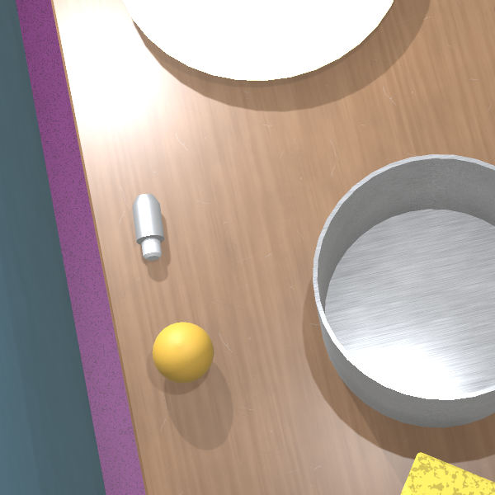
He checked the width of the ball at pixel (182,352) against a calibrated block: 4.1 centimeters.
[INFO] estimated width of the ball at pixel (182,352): 4.1 centimeters
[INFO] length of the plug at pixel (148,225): 4.9 centimeters
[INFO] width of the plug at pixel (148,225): 1.9 centimeters
